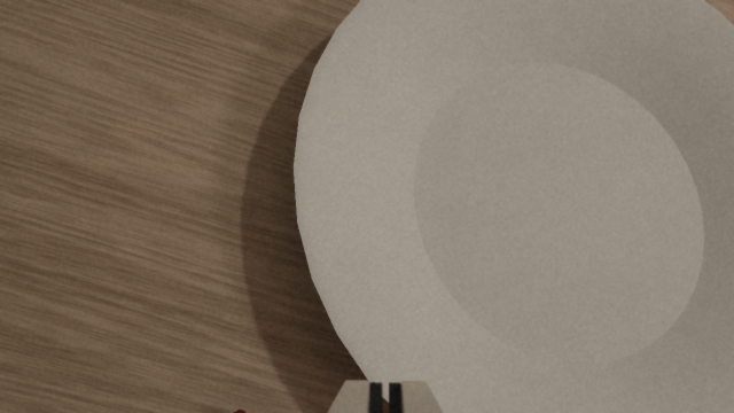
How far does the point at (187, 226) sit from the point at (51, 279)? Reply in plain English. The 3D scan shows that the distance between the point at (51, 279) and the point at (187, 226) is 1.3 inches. 1.3 inches
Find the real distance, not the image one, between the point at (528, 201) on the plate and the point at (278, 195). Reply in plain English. Straight line: 2.7 inches.
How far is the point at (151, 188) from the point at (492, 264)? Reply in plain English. 3.5 inches
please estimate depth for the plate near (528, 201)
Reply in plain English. It's 7.6 inches away.
